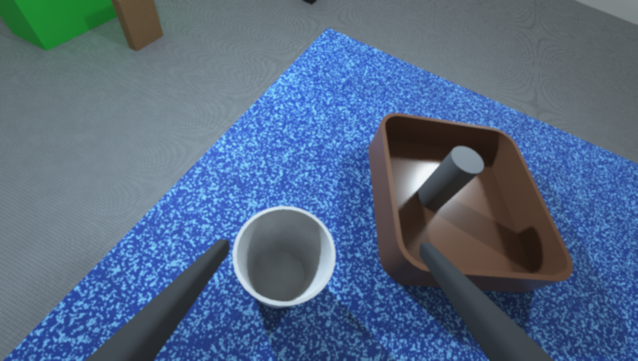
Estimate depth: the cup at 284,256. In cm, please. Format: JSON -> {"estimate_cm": 30.4}
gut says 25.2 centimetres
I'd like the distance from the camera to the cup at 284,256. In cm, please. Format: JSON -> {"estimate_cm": 30.4}
